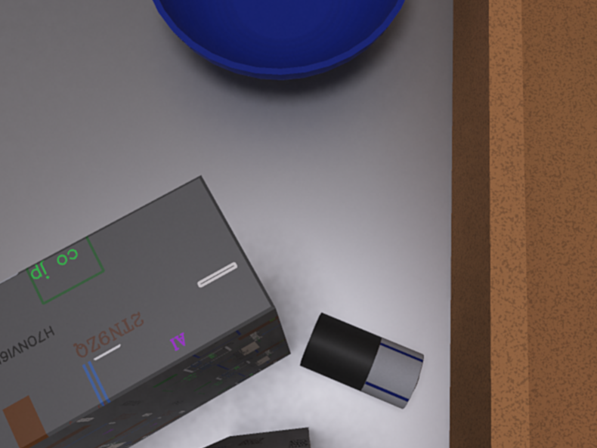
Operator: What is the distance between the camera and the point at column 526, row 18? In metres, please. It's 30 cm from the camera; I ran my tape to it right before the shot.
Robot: 0.3 m, as you mentioned.
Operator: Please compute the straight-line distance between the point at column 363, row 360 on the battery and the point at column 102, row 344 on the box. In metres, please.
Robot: Straight line: 0.13 m.
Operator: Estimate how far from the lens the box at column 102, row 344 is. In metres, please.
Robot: The camera is 0.135 m from the box at column 102, row 344.
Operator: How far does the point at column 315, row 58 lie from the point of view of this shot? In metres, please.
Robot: The depth is 0.29 m.
